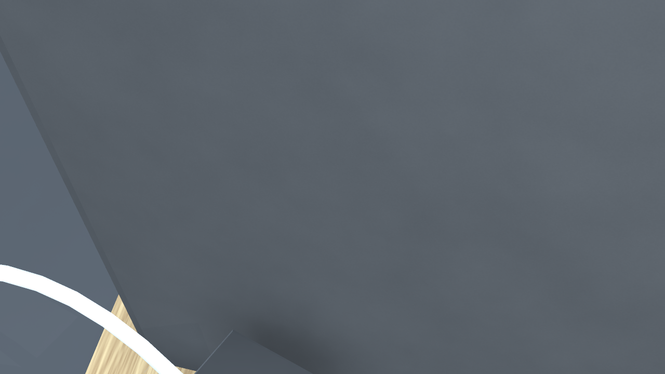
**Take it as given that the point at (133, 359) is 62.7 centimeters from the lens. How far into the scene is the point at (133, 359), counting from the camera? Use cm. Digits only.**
62.7

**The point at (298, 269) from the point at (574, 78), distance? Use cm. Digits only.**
19.8

